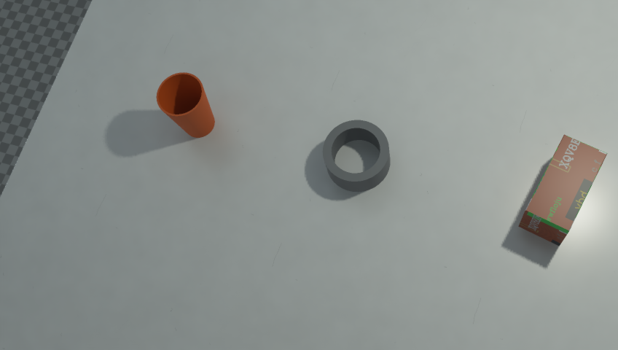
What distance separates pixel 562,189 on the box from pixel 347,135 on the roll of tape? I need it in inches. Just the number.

13.3

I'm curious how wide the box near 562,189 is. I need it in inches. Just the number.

2.5

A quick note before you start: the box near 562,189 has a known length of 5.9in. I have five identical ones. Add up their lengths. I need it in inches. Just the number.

29.5

